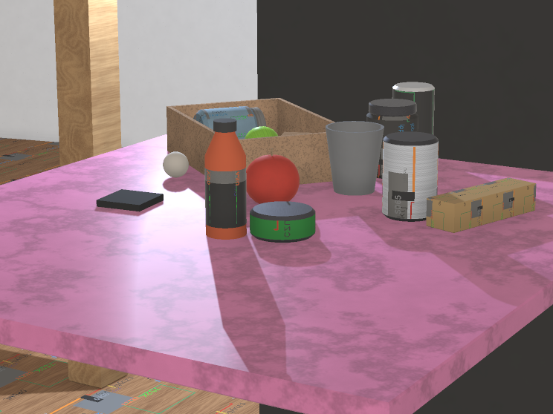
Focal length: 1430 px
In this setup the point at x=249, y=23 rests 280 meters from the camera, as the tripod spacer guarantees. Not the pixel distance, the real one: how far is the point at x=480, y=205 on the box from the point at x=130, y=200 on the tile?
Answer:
About 0.49 meters
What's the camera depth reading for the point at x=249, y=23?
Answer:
That 280 meters doesn't fit this picture. I'd estimate 5.79 meters.
